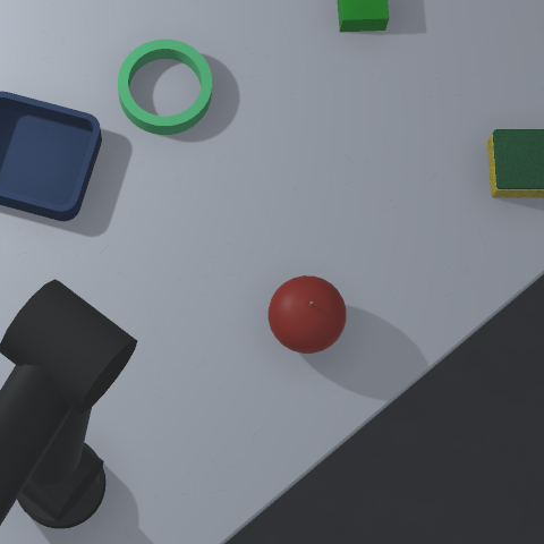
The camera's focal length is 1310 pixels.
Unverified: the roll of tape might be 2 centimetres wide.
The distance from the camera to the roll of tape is 137 centimetres.
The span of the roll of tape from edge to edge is 10 centimetres.
